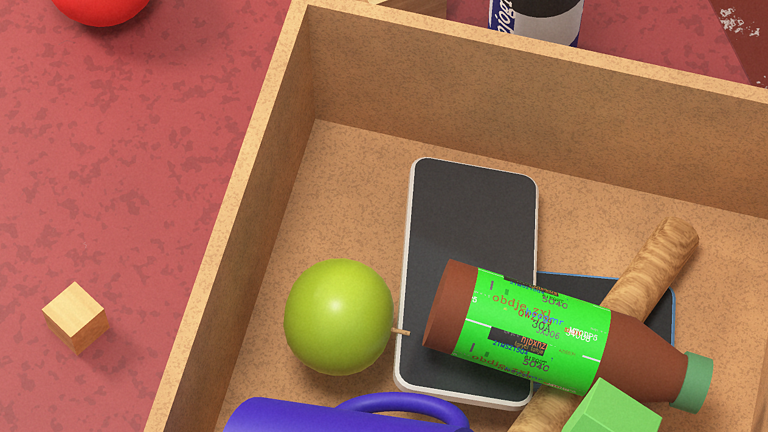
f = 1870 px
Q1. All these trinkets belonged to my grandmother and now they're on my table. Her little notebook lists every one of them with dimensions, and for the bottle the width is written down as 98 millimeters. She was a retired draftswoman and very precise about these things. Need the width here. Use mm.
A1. 98mm

